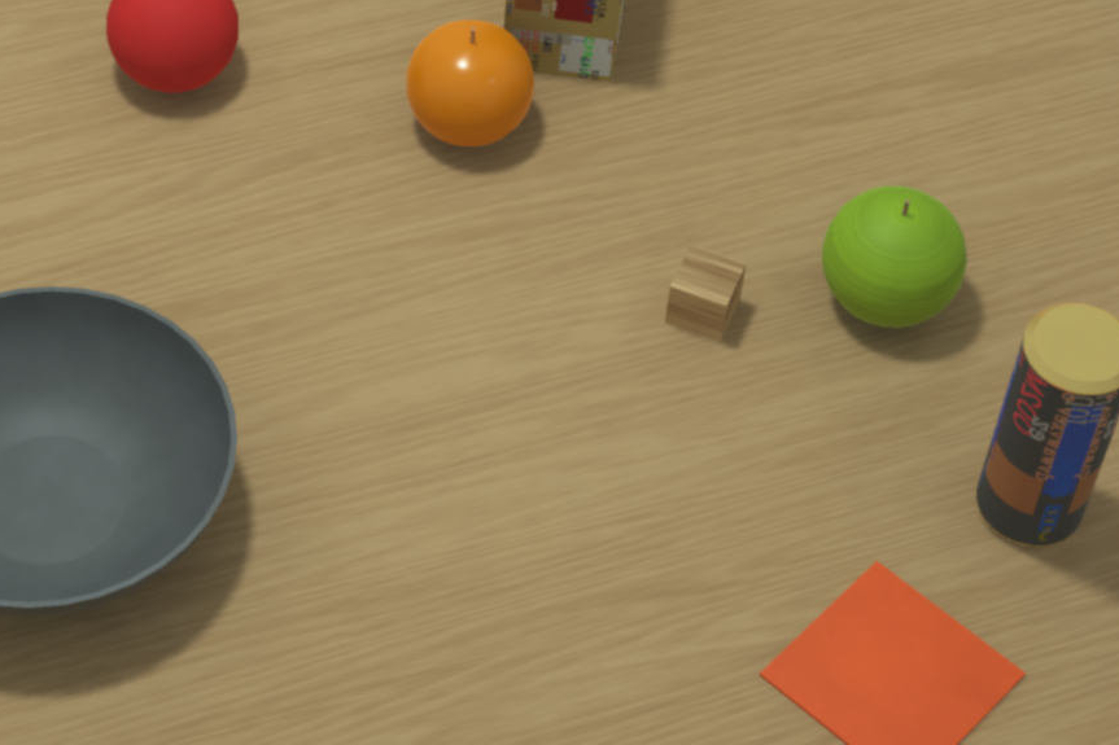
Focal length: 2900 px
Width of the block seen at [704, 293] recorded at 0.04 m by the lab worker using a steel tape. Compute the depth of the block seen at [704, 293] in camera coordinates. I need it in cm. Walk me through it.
True size ≈ 4.0 cm (your figure)
Edges: (672, 281), (737, 304)
Size in pixels = √((737 − 672)² + (304 − 281)²) = 69 px
Distance = focal length × true size / size in pixels = 2900 × 4.0 / 69 = 168.1 cm
